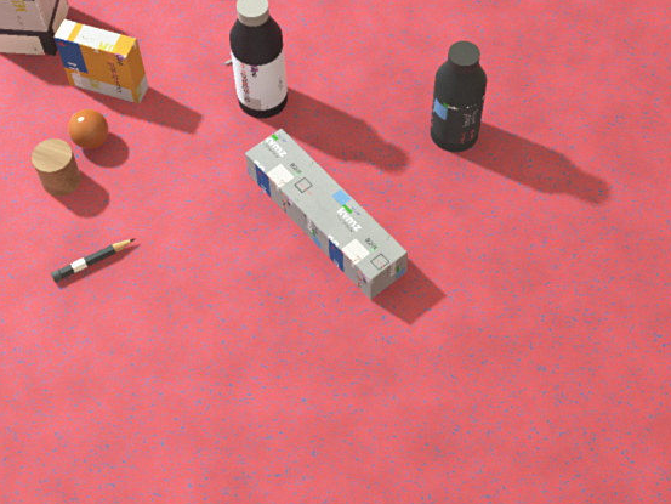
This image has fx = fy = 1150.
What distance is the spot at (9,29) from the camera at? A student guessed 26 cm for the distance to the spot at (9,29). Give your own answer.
120.4 cm
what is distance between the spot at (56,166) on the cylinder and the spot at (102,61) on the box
12.3 cm
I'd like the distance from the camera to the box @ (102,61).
115.7 cm
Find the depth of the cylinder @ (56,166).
111.3 cm
